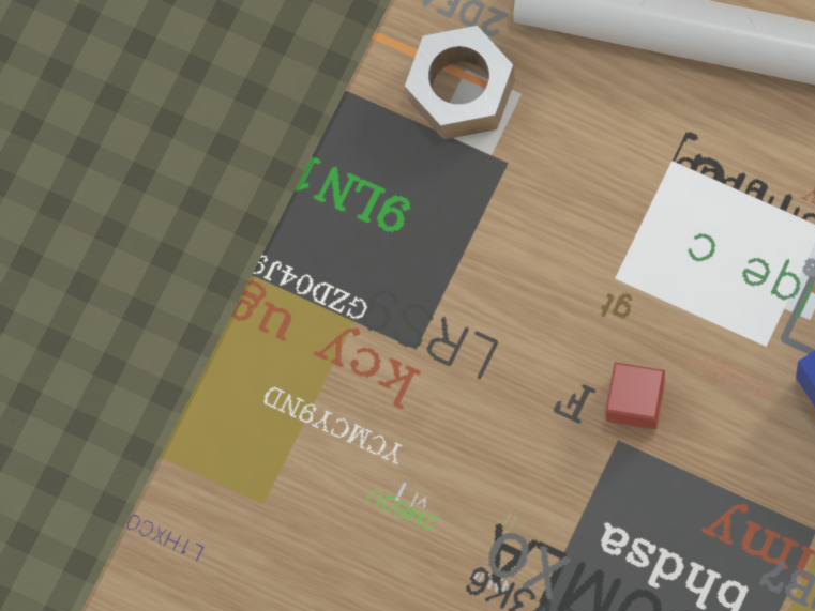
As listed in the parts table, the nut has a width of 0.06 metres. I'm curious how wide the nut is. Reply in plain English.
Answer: The physical width of the nut comes out to 0.06 metres.
